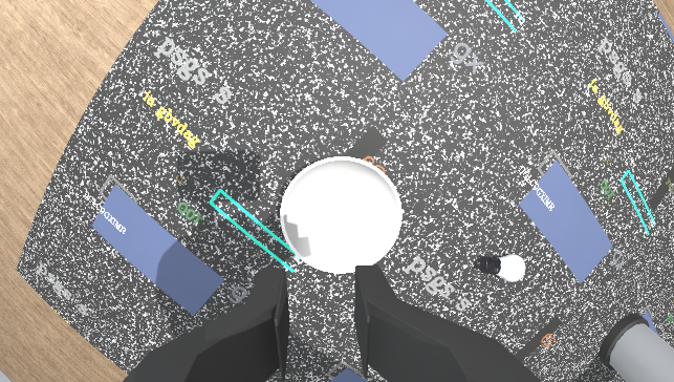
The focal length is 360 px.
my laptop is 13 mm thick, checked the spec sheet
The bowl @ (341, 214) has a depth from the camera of 328 mm.
